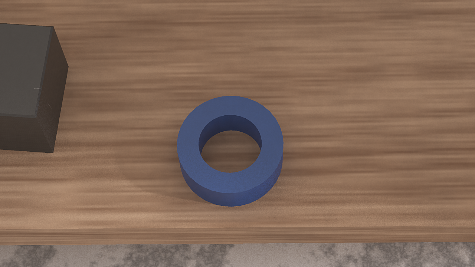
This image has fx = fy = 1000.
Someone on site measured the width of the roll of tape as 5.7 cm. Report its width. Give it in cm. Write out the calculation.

Real size ≈ 5.7 cm (given)
There's nothing to calculate: the width is 5.7 cm.
